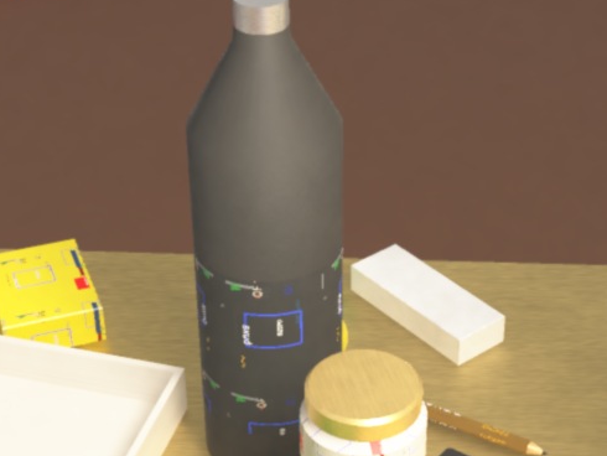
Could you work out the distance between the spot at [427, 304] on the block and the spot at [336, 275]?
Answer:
7.4 inches
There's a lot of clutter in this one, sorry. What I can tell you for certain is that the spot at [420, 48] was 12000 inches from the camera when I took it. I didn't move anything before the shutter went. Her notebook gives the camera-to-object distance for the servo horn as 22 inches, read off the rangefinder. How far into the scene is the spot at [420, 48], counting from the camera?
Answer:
12000 inches can't be right. It looks like about 136.8 inches.
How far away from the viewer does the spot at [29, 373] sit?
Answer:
40.9 inches
